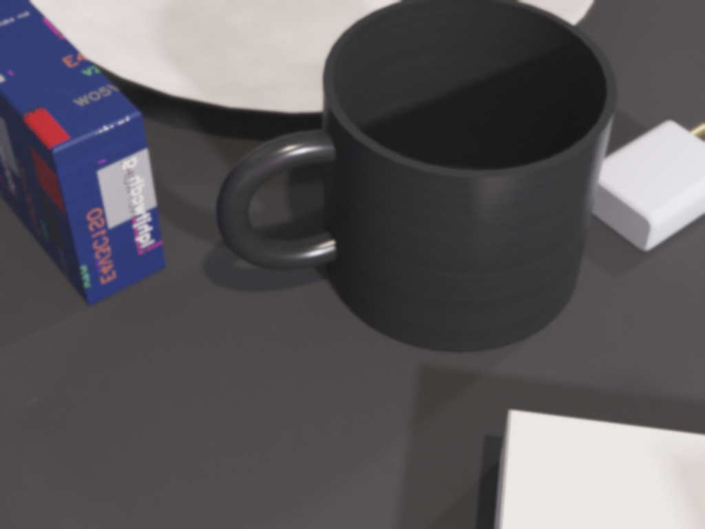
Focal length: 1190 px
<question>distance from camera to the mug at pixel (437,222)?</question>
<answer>The mug at pixel (437,222) sits about 13.4 inches away.</answer>
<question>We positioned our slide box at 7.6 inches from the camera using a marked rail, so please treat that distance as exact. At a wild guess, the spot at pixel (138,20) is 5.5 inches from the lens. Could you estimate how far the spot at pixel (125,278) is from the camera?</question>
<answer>The depth is 15.6 inches.</answer>
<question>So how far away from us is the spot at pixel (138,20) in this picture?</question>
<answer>About 19.2 inches from the camera.</answer>
